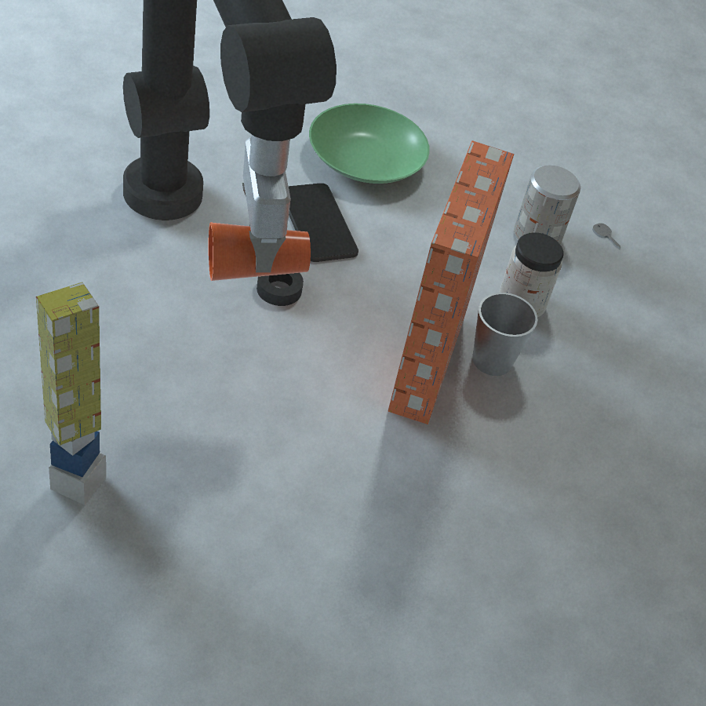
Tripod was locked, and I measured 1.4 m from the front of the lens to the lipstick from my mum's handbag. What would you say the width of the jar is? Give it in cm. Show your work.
Distance from the camera ~ 159.4 cm
Edges: (508, 263), (555, 280)
Size in the image = sqrt((555 - 508)**2 + (280 - 263)**2) = 50 px
Focal length ~ 1190 px
Physical size = distance from the camera * size in the image / focal length = 159.4 * 50 / 1190 = 6.7 cm
